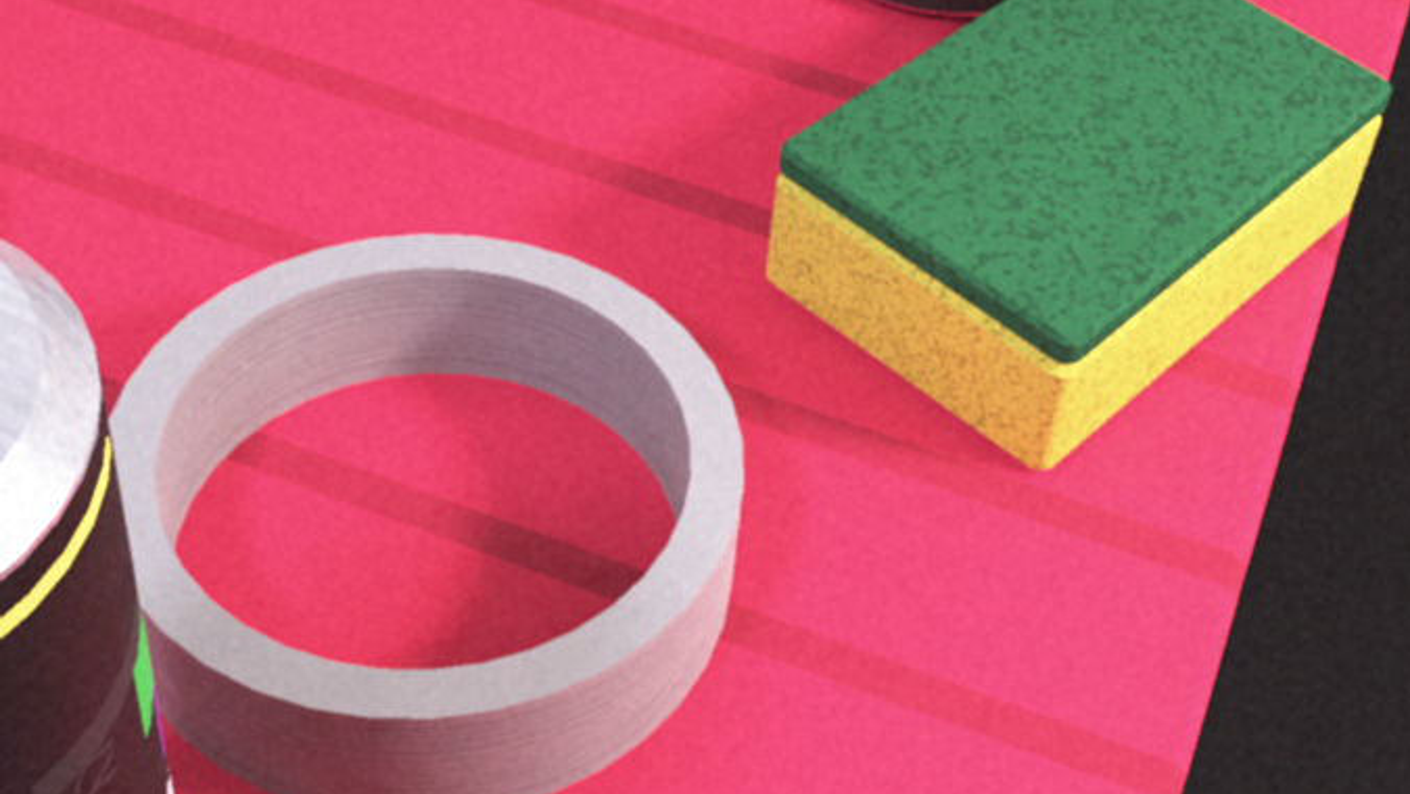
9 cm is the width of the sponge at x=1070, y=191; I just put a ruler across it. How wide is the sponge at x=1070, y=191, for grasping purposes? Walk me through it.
True size ≈ 9.0 cm (given)
There's nothing to calculate: the width is 9.0 cm.
